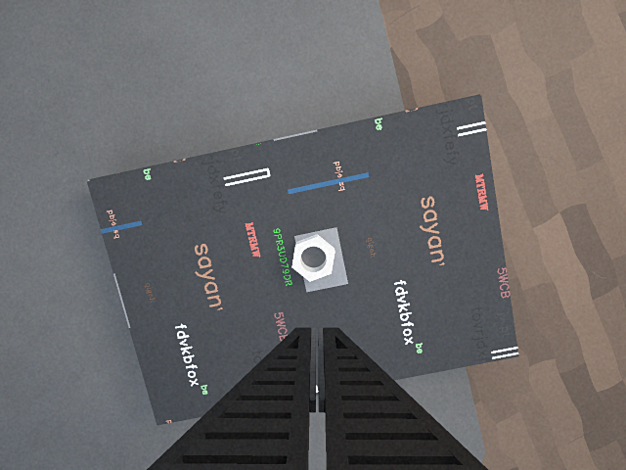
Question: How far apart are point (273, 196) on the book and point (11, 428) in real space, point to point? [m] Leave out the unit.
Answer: 0.221

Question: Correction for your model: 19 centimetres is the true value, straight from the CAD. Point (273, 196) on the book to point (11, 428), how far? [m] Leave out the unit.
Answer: 0.19

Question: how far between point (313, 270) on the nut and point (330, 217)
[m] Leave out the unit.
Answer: 0.024

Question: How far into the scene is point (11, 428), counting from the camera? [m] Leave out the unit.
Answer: 0.191

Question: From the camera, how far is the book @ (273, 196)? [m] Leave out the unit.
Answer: 0.154

